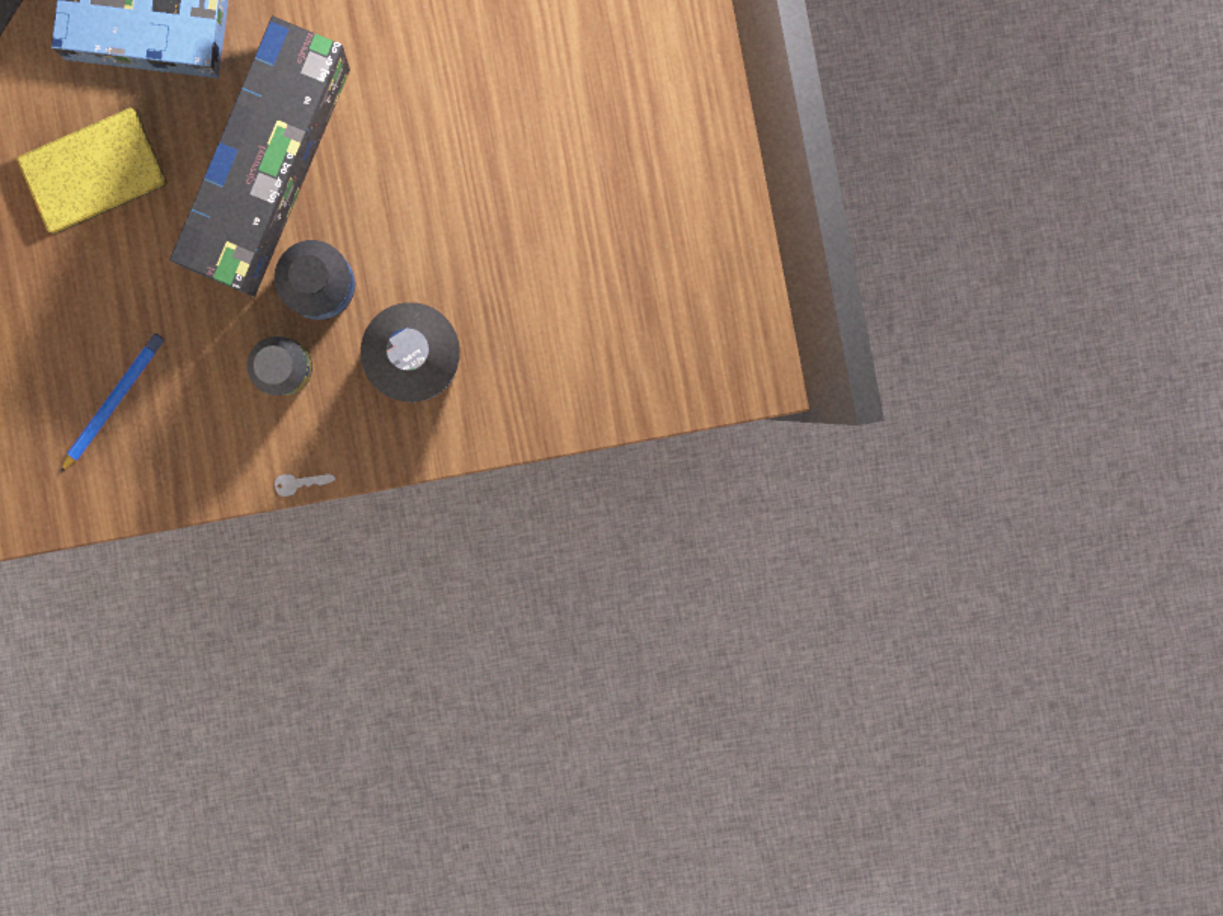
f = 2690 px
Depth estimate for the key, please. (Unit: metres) 2.23 m
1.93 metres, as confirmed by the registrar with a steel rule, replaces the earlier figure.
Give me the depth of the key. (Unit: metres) 1.93 m
